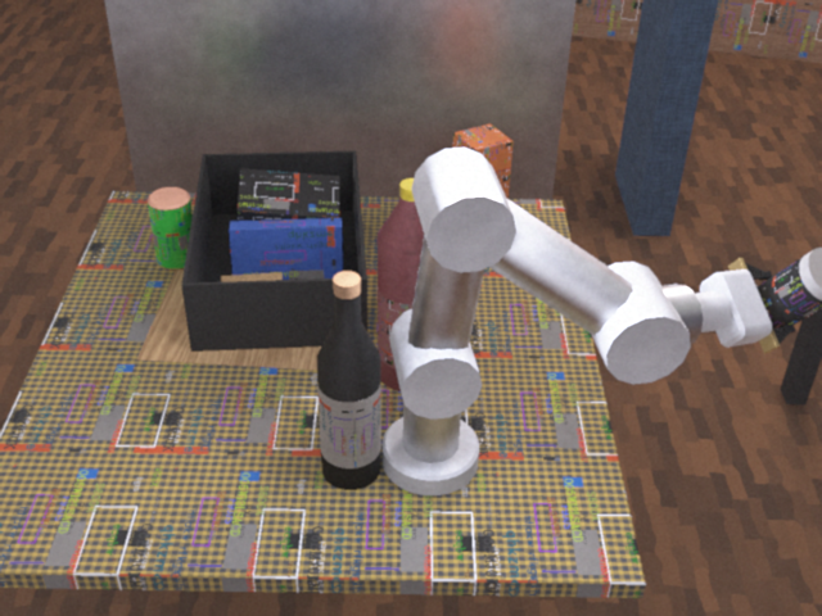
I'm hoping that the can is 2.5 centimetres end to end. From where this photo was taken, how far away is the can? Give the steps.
Actual size ≈ 13.2 cm
Opposite edges: (167, 187), (177, 269)
Size in the image = √((177 − 167)² + (269 − 187)²) = 83 px
Focal length ≈ 1020 px
Depth = focal length × actual size ÷ size in the image = 1020 × 13.2 ÷ 83 = 162.2 cm
